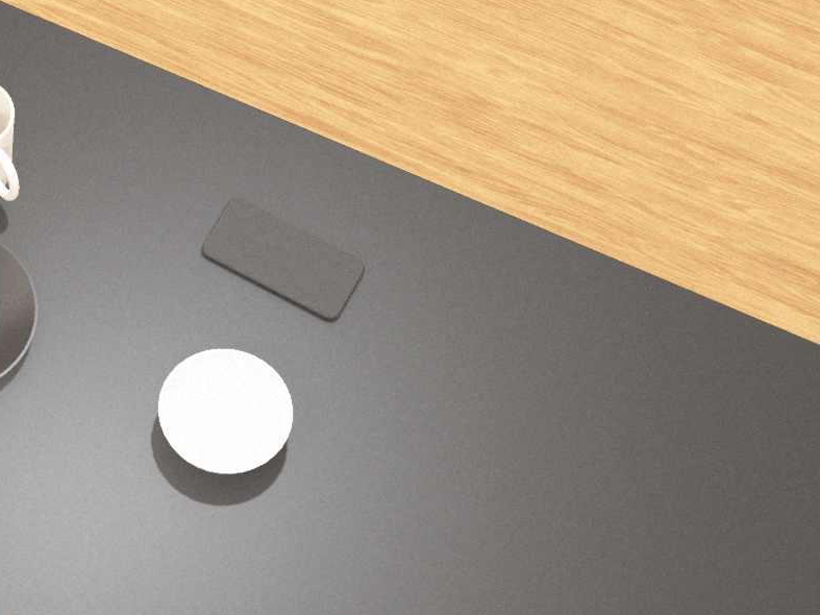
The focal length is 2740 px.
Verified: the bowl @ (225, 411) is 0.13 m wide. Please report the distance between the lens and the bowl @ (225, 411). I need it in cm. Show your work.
Real size = 13.0 cm (given)
Edge pixels: (158, 411), (292, 411)
Size in the image = 292 - 158 = 134 px
Distance = focal length · real size / size in the image = 2740 · 13.0 / 134 = 265.8 cm
